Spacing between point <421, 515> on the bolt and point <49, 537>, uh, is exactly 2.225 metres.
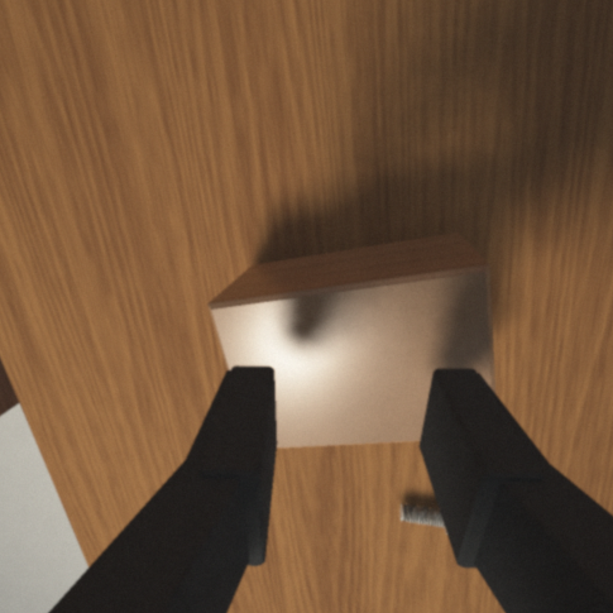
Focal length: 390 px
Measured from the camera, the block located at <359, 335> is 0.13 metres away.
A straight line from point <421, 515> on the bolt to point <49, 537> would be 2.225 metres long.
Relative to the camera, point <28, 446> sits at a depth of 1.608 metres.
